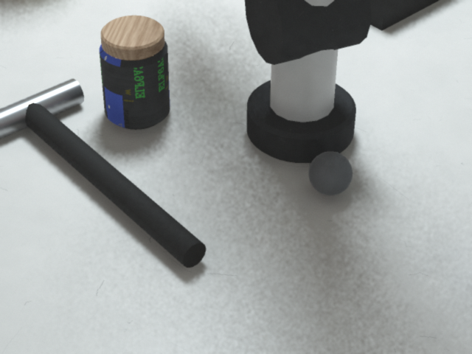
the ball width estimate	39 millimeters
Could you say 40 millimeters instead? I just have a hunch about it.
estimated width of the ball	39 millimeters
